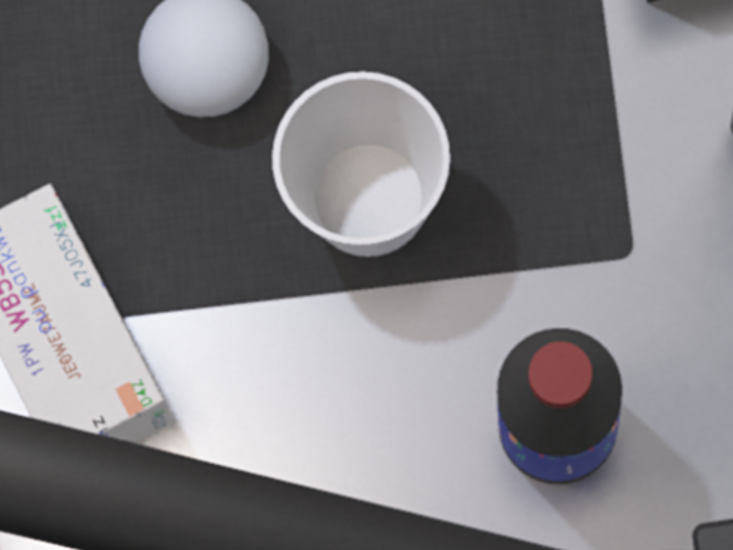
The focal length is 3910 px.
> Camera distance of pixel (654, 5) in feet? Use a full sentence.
The depth of pixel (654, 5) is 6.8 ft.
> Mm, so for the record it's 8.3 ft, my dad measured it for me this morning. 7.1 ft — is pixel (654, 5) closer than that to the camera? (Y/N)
N.
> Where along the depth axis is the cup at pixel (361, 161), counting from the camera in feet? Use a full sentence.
The depth of the cup at pixel (361, 161) is 8.2 ft.
